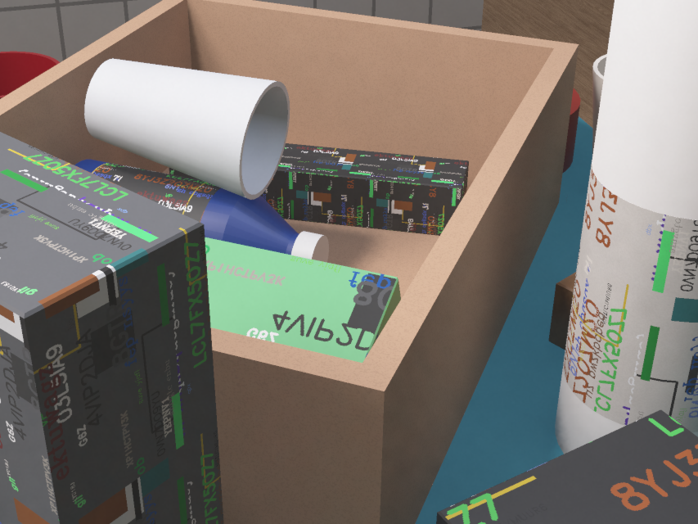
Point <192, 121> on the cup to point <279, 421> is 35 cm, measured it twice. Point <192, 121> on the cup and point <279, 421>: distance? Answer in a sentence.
It comes to 35 cm.
